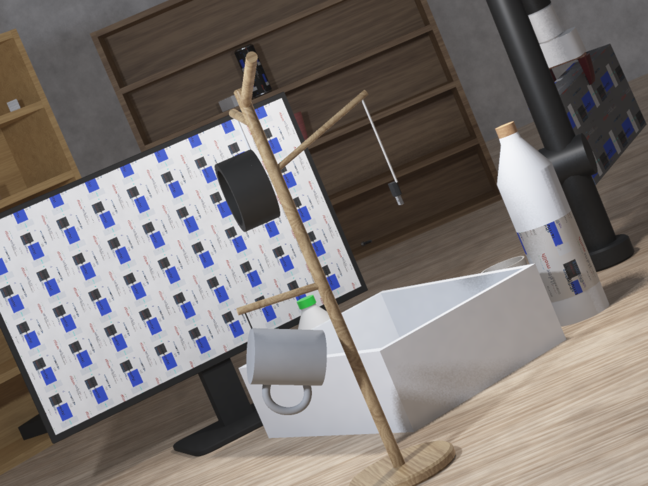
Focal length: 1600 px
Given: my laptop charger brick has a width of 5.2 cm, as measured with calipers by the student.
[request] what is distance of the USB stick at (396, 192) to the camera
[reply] ~195 cm.
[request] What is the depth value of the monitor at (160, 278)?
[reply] ~263 cm.
